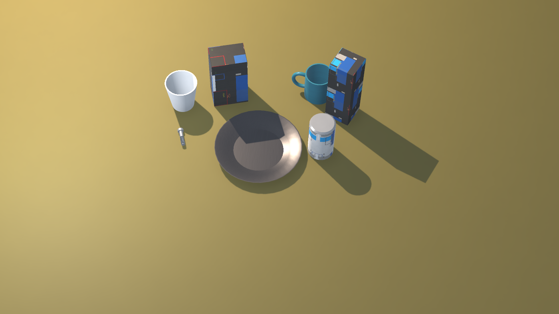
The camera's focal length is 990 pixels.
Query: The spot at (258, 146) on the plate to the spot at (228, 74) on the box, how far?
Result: 20 centimeters
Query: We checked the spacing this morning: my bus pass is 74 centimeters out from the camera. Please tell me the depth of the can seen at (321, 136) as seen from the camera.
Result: 245 centimeters
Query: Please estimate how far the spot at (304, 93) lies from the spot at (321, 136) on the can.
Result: 24 centimeters
